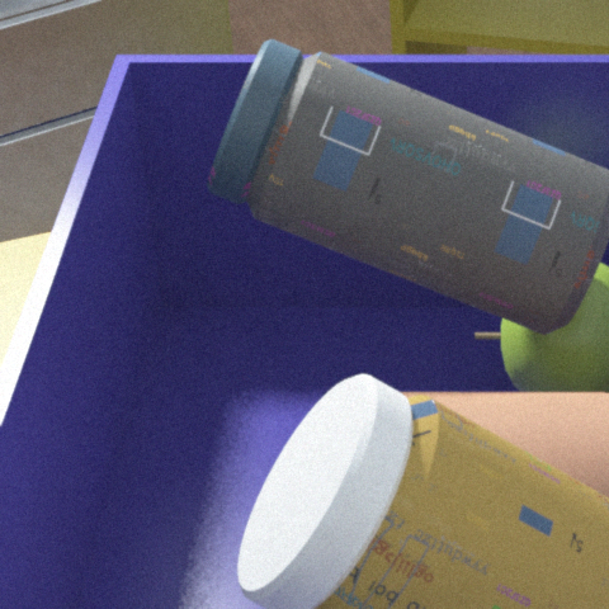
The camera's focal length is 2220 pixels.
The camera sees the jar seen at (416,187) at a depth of 773 millimetres.
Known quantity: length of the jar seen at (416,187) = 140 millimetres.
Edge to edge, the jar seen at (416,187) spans 64 millimetres.
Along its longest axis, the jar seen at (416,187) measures 140 millimetres.
